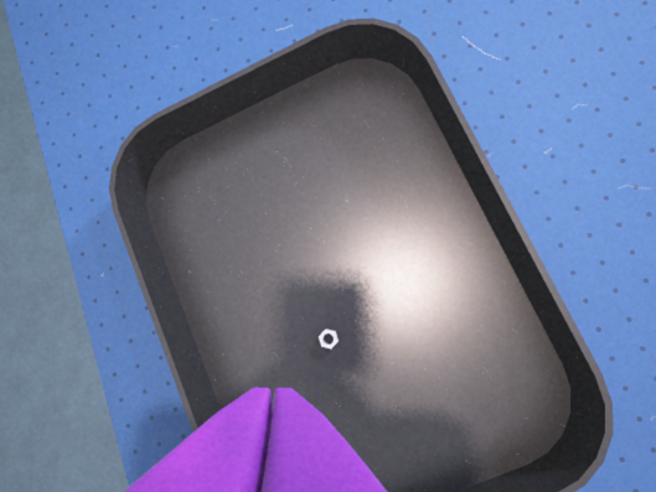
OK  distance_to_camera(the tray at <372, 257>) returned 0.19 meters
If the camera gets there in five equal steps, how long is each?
0.038 meters
